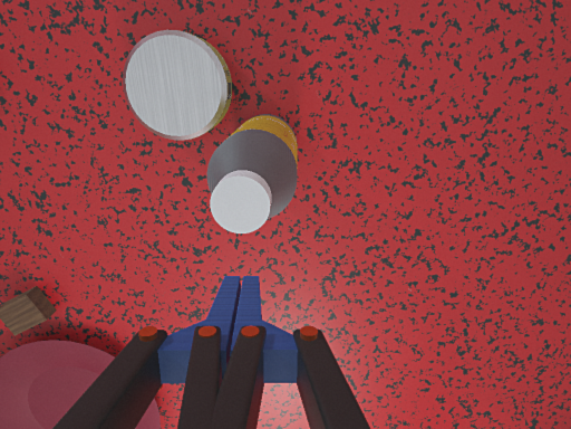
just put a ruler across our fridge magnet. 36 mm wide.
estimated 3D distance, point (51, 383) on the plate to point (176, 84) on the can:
379 mm
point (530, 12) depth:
325 mm
